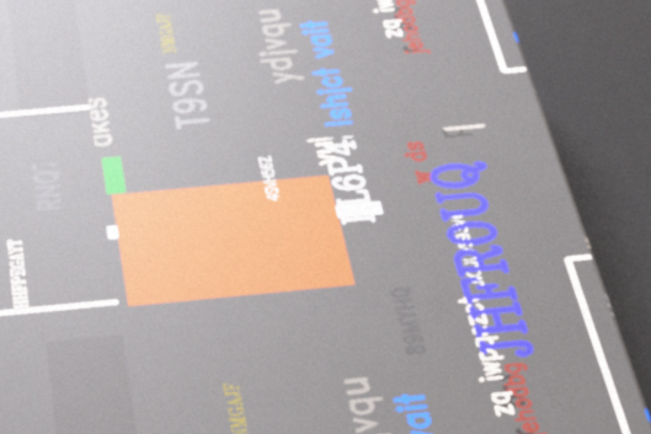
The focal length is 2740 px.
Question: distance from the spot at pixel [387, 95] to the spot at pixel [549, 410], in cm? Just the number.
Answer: 10.1

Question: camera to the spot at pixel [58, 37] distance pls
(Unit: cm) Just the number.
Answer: 59.8

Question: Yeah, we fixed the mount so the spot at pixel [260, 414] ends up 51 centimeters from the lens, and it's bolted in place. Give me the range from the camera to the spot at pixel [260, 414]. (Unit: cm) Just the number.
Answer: 51

